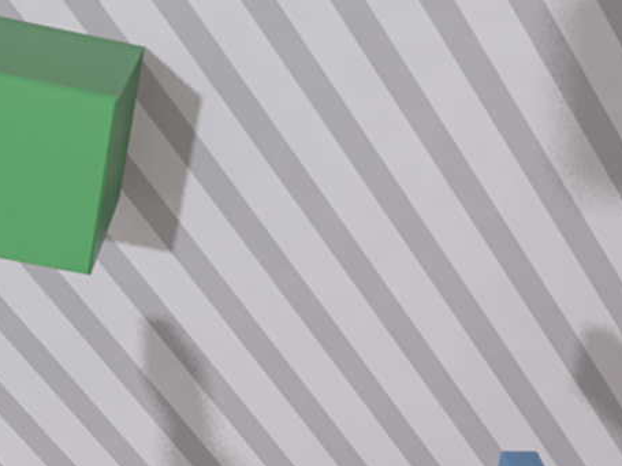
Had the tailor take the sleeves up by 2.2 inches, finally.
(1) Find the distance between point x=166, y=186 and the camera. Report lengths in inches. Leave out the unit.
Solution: 9.5
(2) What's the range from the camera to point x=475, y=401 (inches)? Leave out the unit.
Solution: 10.6
